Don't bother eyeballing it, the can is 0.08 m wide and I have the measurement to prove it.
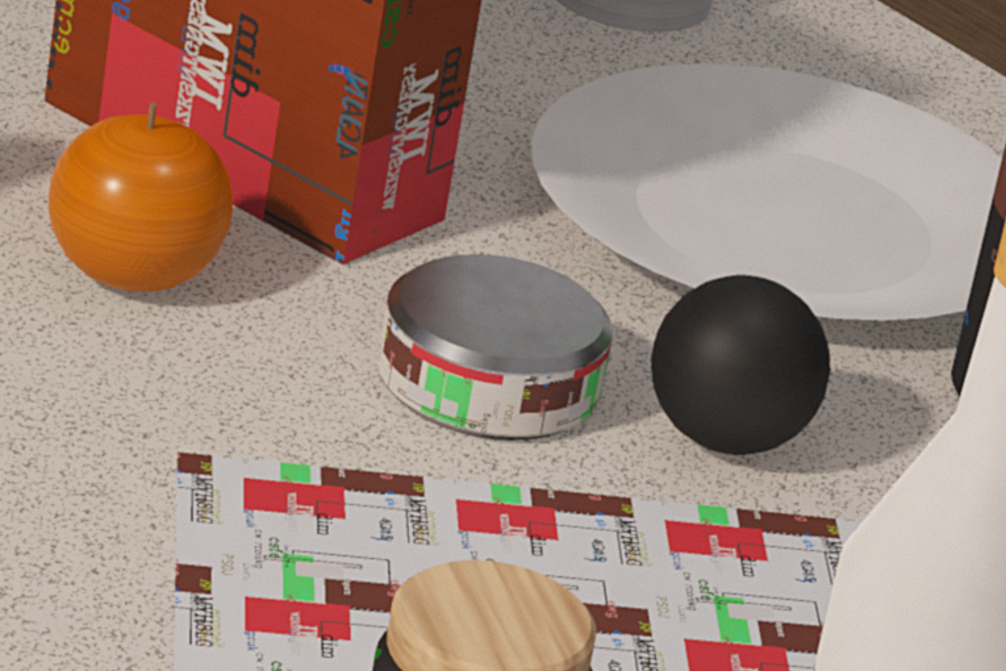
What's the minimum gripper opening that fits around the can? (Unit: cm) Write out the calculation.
Real size ≈ 8.0 cm (your figure)
So the width is 8.0 cm.
